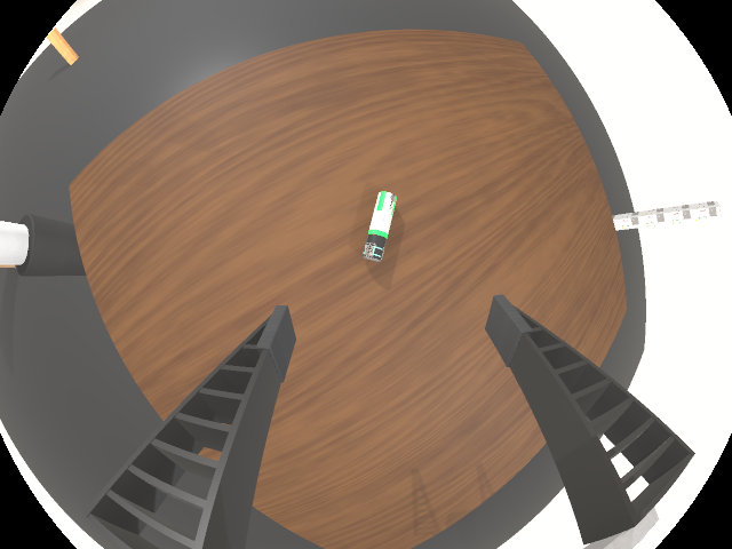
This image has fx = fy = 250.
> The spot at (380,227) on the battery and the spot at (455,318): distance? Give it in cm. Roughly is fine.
That's roughly 14 centimetres.
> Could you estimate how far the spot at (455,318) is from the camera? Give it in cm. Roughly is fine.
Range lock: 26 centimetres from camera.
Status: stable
Depth: 26 centimetres.
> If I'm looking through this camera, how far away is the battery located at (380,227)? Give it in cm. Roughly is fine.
It's 22 centimetres away.
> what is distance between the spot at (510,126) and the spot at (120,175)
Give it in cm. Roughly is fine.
Straight line: 53 centimetres.
